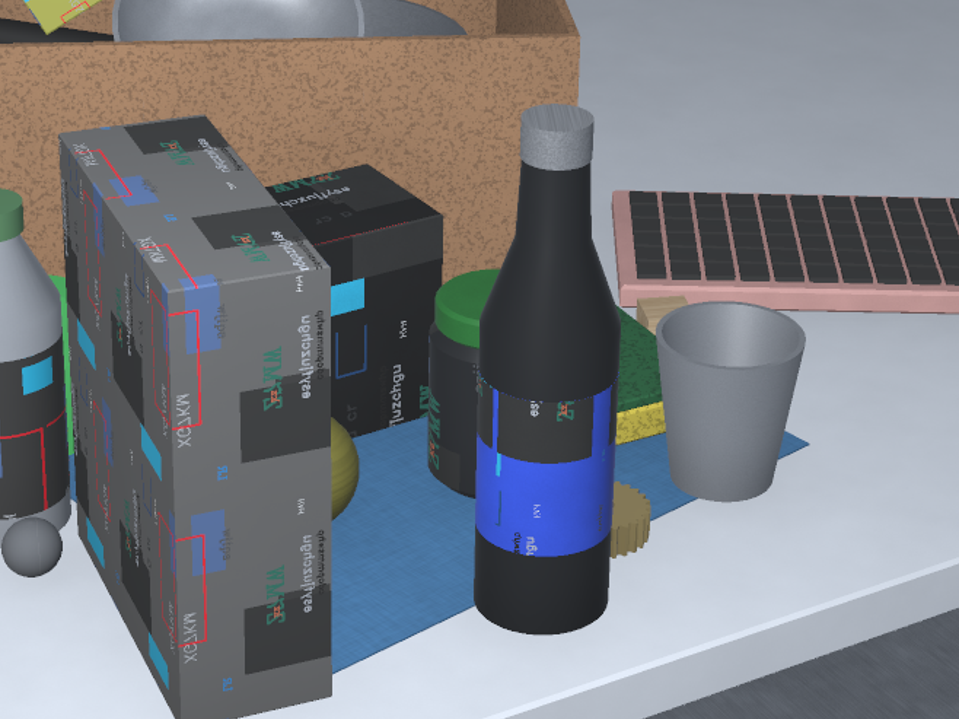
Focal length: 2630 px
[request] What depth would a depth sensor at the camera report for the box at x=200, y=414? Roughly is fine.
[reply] The camera is 101 cm from the box at x=200, y=414.
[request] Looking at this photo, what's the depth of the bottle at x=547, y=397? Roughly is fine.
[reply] Somewhere near 110 cm.
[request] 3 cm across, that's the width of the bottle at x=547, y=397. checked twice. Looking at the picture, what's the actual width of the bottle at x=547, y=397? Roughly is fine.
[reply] The stated value is 3 cm.
